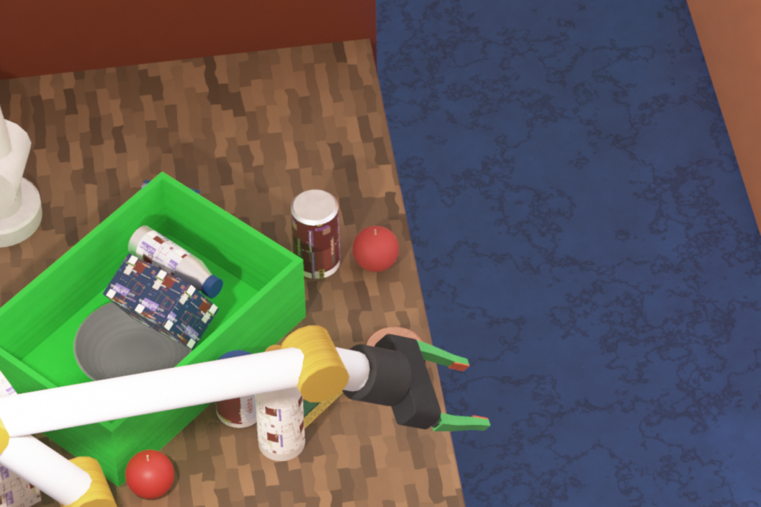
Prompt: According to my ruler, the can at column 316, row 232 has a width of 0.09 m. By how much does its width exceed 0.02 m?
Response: 0.07 m

